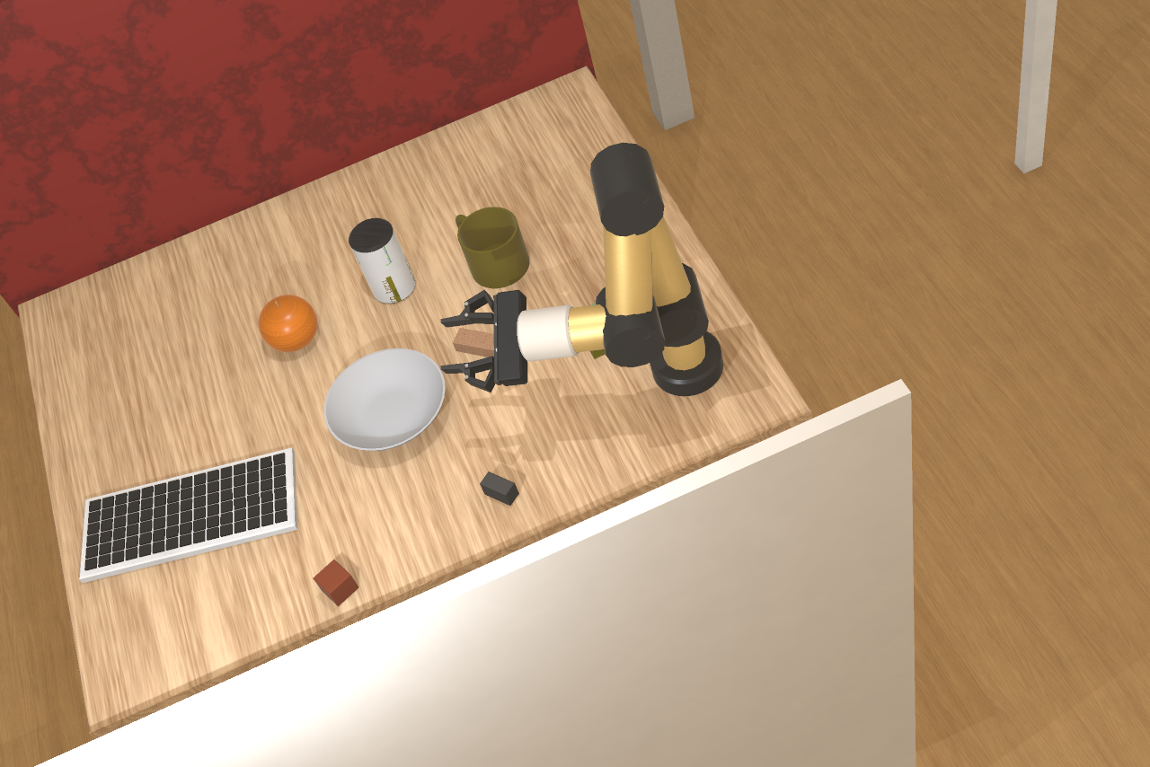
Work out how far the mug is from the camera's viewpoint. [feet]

6.8 ft

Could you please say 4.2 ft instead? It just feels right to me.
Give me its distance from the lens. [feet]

6.8 ft

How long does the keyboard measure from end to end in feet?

1 ft

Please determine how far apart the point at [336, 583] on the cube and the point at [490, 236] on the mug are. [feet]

2 ft

